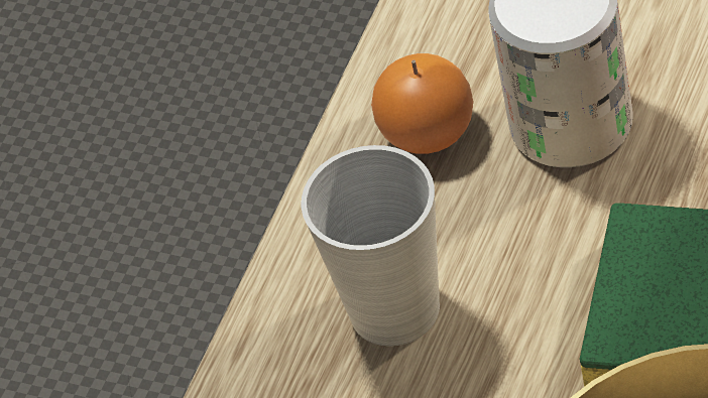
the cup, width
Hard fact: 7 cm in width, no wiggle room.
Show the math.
Physical size = 7.0 cm (as stated)
No estimate is needed, so the answer is 7.0 cm.
